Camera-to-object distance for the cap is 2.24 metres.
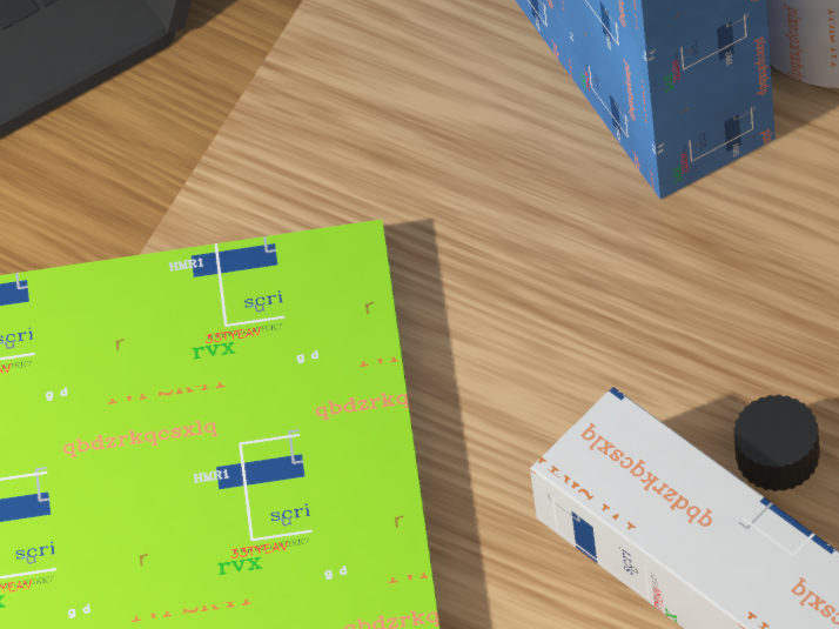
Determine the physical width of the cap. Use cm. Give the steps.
Depth ≈ 224.0 cm (given)
Edge pixels: (734, 445), (817, 440)
Apparent size = √((817 − 734)² + (445 − 440)²) = 83 px
Focal length ≈ 6360 px
Physical size = depth × apparent size ÷ focal length = 224.0 × 83 ÷ 6360 = 2.9 cm
